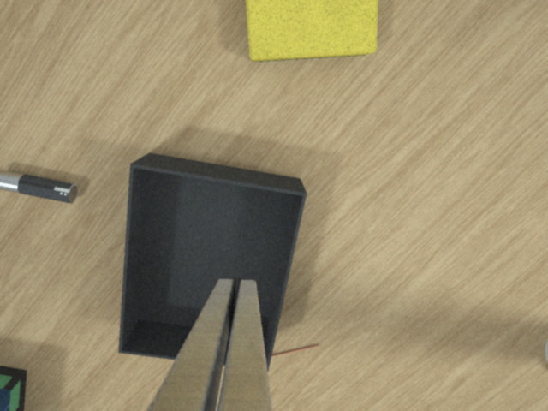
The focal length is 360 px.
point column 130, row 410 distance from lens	42.6 cm
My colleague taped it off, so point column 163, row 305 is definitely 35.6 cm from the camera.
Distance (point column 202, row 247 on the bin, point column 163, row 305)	7.4 cm
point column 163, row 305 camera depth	35.6 cm
